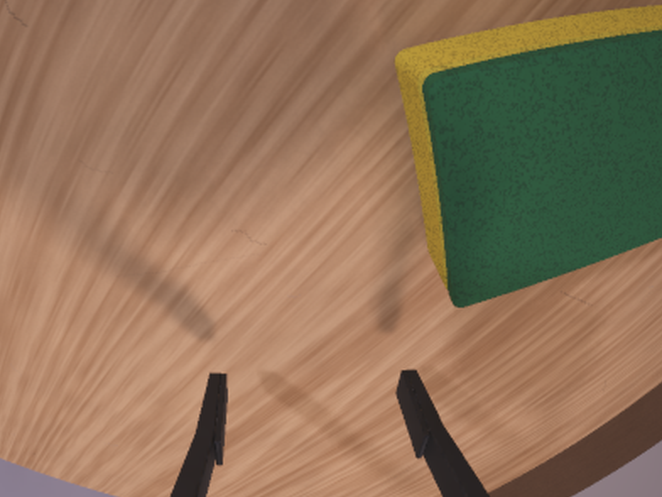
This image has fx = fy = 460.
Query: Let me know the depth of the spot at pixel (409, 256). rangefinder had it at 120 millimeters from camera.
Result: 120 millimeters
